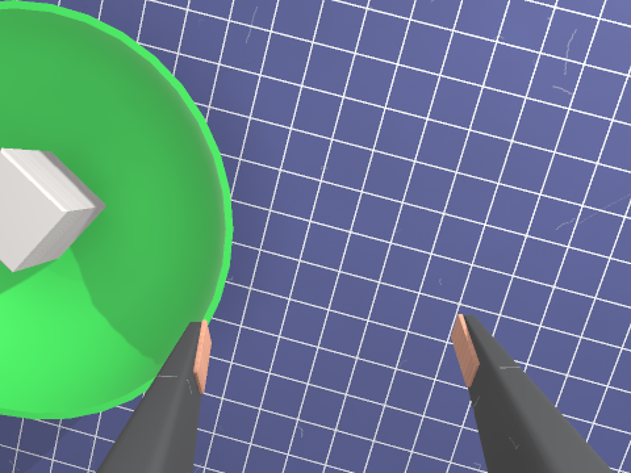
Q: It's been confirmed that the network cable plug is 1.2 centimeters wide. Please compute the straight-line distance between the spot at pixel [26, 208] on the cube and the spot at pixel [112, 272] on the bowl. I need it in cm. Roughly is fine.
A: Estimated: 6 centimeters.
